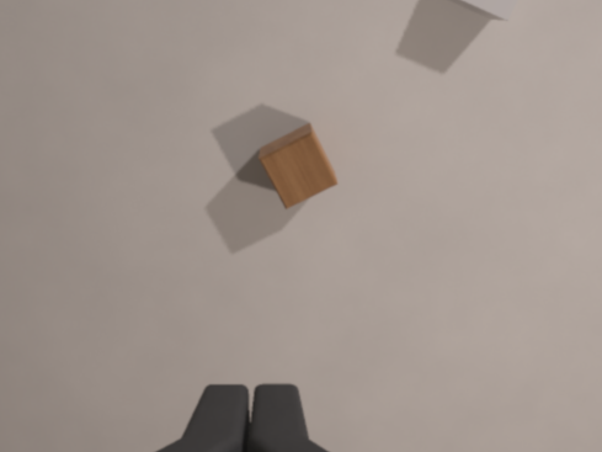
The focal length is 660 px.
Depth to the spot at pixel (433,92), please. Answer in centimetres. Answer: 30.2 cm
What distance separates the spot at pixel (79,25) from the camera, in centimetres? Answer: 29 cm
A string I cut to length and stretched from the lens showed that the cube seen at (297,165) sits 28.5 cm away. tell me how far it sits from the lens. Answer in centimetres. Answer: 28.5 cm
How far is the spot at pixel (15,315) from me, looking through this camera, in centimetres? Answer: 33.3 cm
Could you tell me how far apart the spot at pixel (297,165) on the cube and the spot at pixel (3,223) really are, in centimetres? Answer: 14.8 cm
